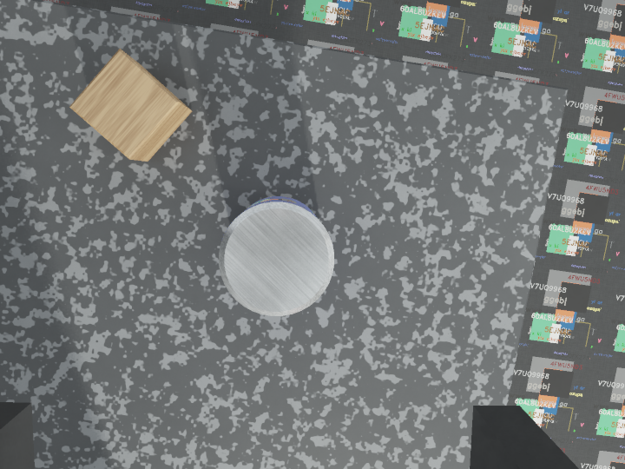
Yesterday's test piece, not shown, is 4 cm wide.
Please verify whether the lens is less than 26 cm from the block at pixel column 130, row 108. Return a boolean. False
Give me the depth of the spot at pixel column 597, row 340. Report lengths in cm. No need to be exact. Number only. 111
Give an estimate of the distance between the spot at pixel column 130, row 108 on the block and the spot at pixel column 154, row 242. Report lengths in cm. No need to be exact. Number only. 12
